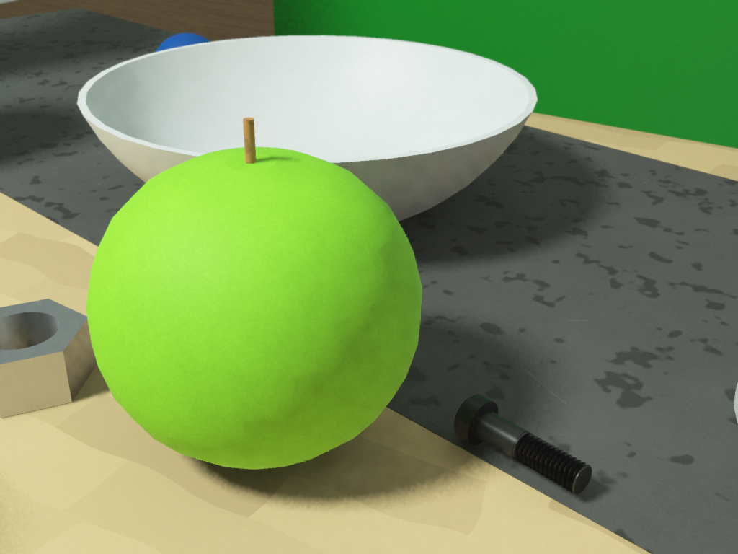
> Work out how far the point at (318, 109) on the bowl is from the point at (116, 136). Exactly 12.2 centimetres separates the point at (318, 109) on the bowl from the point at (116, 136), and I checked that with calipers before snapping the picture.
12.2 centimetres
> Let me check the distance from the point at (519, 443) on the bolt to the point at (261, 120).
20.7 centimetres
